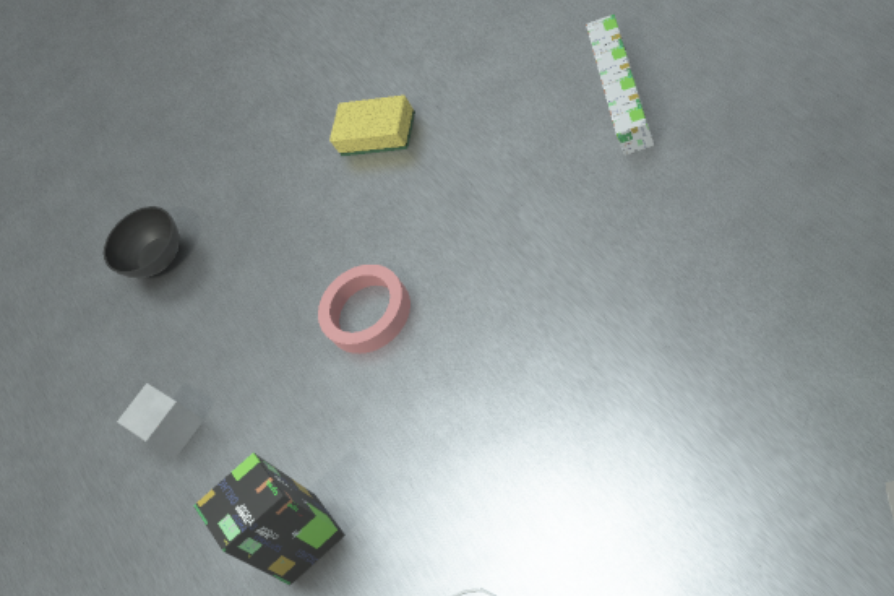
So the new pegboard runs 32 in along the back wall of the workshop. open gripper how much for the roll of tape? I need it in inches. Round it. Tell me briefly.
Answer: 4 in or so.
